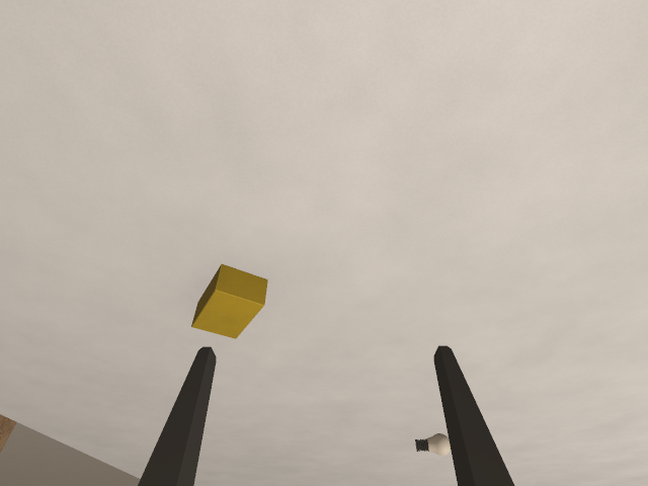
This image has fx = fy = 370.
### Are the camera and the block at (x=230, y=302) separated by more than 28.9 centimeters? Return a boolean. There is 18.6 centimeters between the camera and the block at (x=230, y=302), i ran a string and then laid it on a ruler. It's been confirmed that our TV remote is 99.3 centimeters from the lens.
False.

